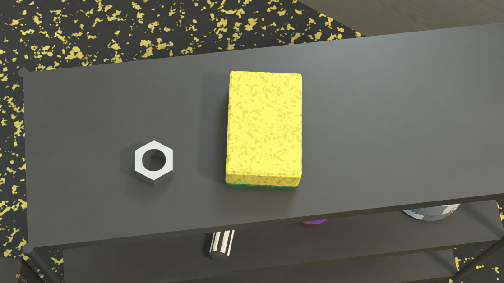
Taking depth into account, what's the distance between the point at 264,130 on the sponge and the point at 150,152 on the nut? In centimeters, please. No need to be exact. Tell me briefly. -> Roughly 10 cm.
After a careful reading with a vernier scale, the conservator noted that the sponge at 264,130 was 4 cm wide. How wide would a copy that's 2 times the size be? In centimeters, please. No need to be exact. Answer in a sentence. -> That would be 8 cm.
